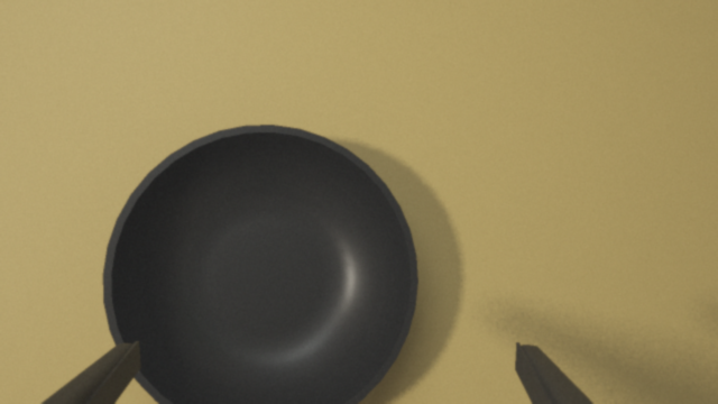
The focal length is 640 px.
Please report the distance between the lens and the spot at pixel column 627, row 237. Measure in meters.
0.299
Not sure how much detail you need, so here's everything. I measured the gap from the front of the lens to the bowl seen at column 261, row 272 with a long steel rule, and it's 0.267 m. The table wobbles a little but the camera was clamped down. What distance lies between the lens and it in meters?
0.267
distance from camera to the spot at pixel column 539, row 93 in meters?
0.298
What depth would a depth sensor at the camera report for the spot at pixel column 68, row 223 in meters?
0.26
